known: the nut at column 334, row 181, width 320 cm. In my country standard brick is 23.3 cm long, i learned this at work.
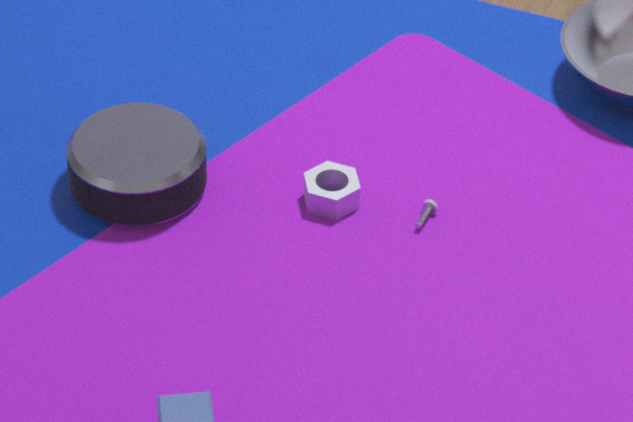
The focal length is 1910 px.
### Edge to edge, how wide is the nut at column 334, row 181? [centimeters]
About 3.4 cm, going by the photo. Is 320 cm a typo?

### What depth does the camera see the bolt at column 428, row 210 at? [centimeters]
Maybe 117.1 cm.

